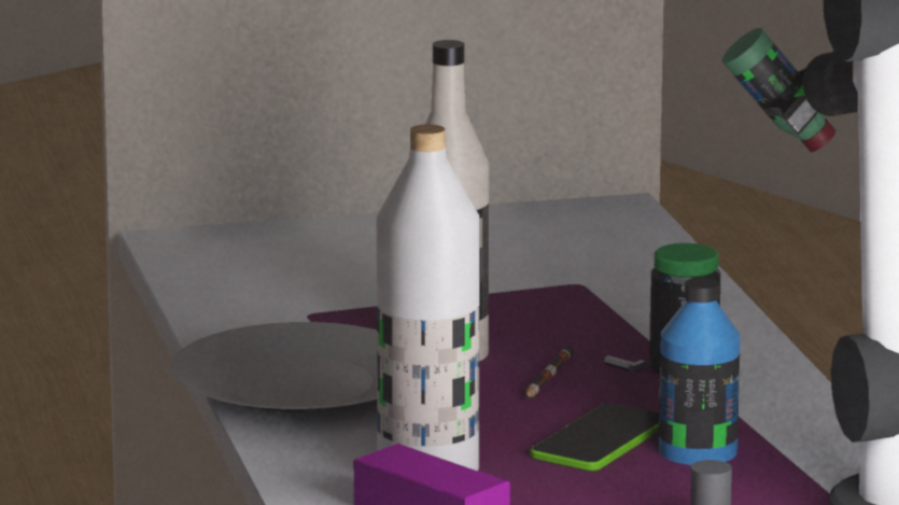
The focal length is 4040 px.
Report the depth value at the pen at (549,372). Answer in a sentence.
The pen at (549,372) has a depth from the camera of 374 cm.

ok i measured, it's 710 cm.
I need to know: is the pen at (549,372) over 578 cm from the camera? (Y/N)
Y

